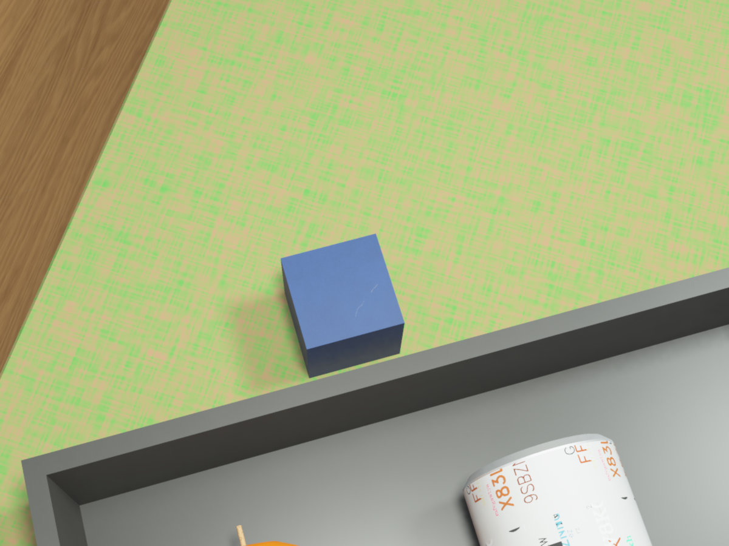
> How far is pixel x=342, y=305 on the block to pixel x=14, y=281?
78.5 centimeters
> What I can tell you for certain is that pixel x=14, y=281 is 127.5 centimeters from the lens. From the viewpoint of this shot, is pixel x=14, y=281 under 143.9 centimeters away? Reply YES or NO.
YES
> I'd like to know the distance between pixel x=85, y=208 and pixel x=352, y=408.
19.5 centimeters
